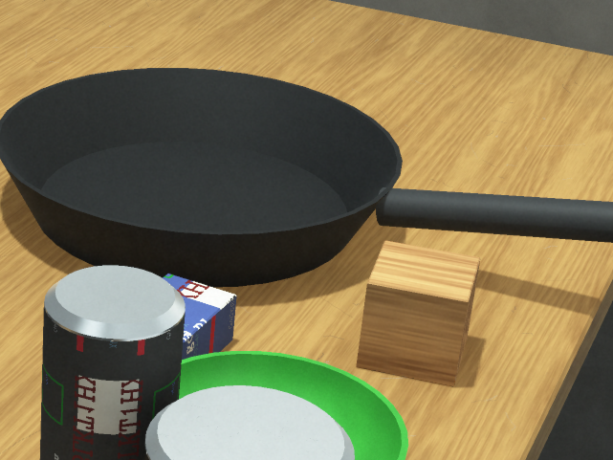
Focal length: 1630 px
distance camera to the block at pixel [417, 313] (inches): 32
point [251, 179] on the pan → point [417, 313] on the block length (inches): 9
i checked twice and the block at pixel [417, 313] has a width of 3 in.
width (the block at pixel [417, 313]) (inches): 3
